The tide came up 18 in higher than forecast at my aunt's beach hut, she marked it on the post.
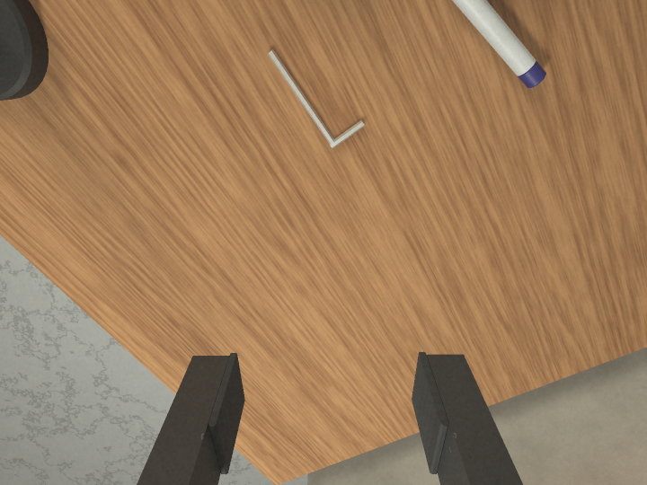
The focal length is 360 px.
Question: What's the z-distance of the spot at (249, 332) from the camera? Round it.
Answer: 15 in

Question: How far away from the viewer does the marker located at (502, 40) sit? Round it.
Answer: 10 in

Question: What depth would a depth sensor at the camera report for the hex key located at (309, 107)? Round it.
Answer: 11 in

